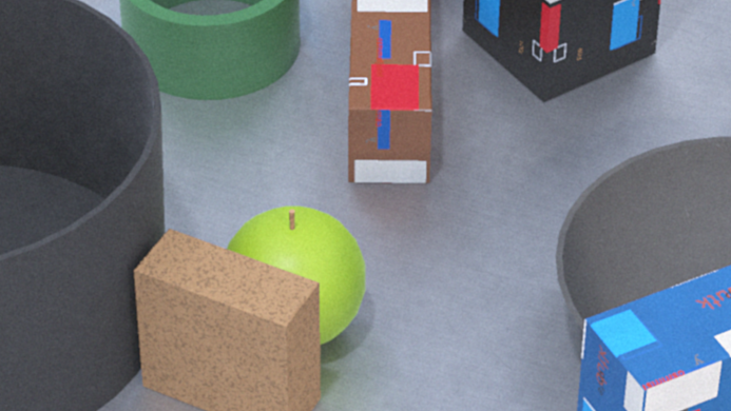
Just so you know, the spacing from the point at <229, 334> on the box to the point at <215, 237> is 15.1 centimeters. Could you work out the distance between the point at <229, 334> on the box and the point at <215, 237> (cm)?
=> 15.1 centimeters
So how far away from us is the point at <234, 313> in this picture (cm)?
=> 121.1 centimeters
